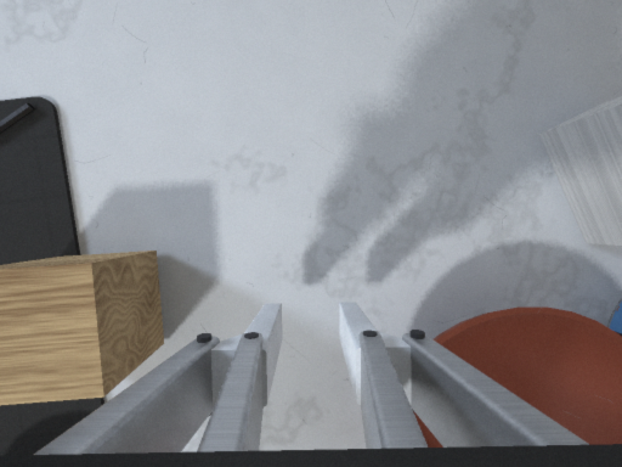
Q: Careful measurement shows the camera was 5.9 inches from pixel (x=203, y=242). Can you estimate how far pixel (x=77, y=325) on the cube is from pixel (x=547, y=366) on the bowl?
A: about 8 inches
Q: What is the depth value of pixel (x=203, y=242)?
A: 5.9 inches
